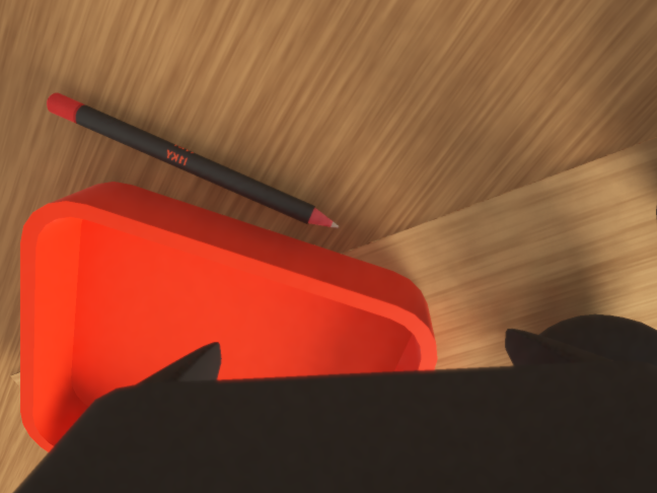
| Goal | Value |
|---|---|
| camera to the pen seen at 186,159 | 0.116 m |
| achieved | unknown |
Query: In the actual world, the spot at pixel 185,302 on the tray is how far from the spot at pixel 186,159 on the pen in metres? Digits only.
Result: 0.071
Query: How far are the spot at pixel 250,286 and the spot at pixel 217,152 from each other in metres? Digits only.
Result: 0.062
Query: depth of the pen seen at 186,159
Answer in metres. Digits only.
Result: 0.165
